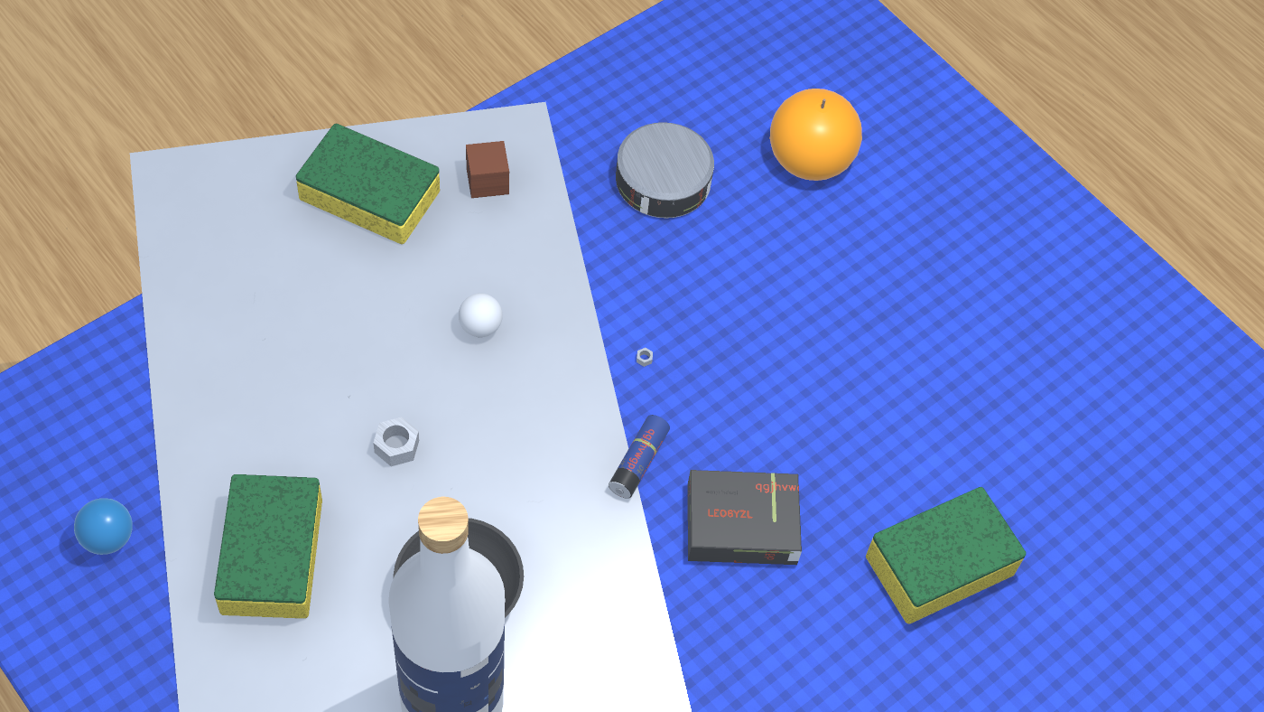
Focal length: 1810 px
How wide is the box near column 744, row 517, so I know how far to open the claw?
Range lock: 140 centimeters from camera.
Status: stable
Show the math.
Depth = 140.0 cm, as given
Opposite edges: (688, 515), (799, 519)
Span in pixels = √((799 - 688)² + (519 - 515)²) = 111 px
Actual span = depth · span in pixels / focal length = 140.0 · 111 / 1810 = 8.6 cm
